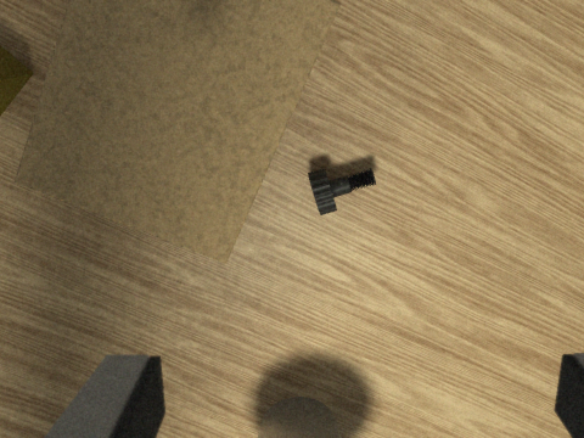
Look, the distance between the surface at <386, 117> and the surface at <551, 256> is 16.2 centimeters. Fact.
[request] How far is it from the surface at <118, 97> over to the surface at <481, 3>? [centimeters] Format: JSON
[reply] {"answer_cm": 22.7}
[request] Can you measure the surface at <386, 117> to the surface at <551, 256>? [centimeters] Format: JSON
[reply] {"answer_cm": 16.2}
